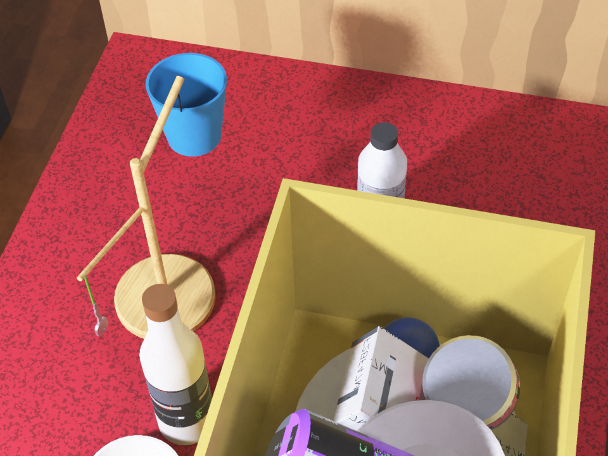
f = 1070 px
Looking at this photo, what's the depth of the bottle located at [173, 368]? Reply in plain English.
Depth: 999 mm.
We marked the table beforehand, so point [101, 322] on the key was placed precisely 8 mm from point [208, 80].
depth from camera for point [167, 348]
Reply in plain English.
985 mm, roughly.
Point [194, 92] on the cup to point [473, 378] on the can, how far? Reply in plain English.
roughly 449 mm
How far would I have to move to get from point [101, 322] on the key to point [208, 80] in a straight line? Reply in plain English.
Roughly 285 mm. The 8 mm figure must have the wrong number or unit.
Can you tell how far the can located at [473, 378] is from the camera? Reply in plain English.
That's 961 mm.
